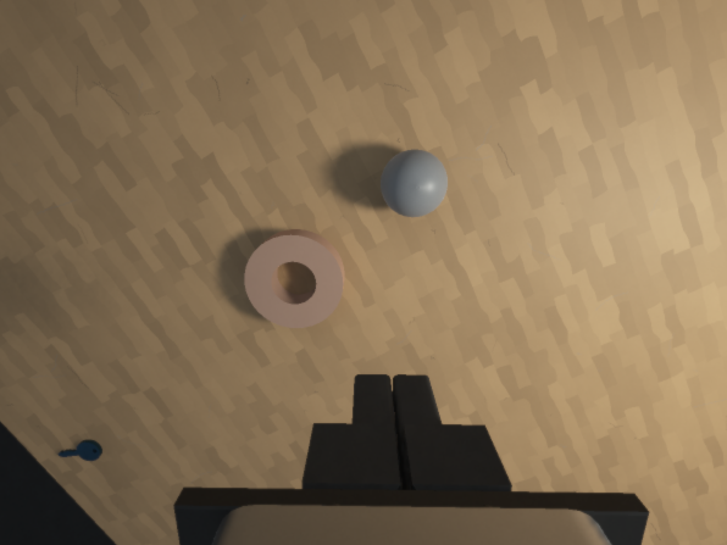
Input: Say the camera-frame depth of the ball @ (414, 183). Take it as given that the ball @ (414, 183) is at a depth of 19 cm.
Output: 19 cm
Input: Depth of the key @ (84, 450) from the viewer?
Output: approximately 28.4 cm
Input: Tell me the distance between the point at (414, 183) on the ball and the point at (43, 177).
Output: approximately 21.6 cm
